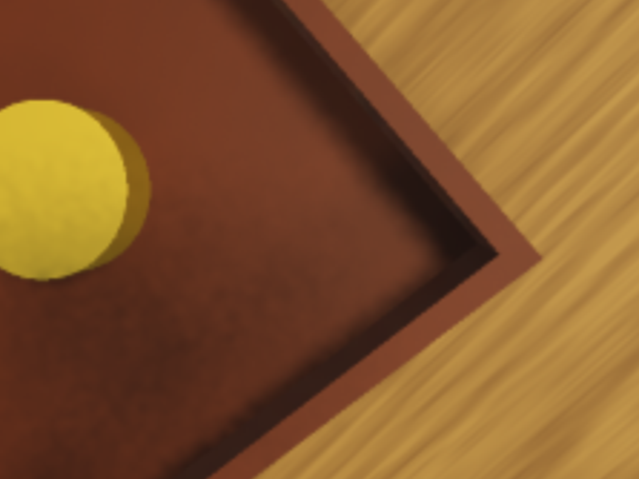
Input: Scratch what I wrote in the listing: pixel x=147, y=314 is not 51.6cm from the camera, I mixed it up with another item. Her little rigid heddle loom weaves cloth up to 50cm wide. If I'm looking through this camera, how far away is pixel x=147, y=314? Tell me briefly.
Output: Close to 23.9cm.
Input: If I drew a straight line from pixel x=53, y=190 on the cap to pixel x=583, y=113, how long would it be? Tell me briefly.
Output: 12.5cm or so.
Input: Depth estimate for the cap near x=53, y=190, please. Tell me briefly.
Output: 21.4cm from the camera.
